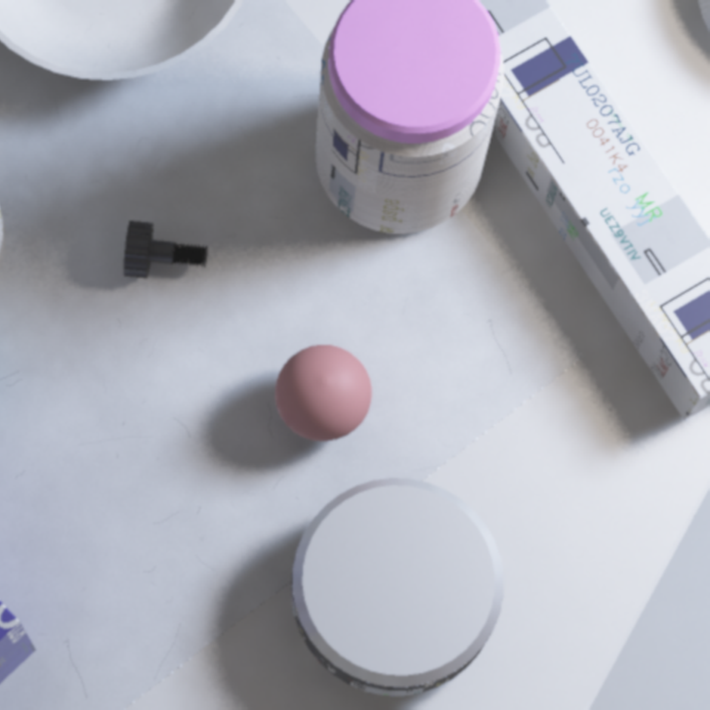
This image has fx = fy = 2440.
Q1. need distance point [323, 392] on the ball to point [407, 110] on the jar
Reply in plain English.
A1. Roughly 126 mm.

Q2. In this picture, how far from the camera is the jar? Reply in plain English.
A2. It's 940 mm away.

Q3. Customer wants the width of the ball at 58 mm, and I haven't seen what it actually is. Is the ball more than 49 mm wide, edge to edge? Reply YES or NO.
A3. NO

